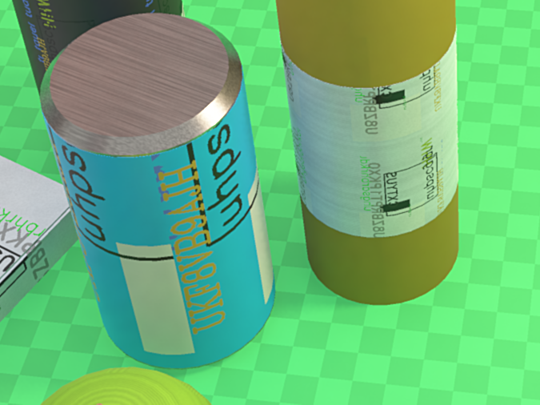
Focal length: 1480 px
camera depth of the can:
47.1 cm
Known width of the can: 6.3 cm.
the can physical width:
6.3 cm
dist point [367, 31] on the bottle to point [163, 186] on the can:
8.1 cm
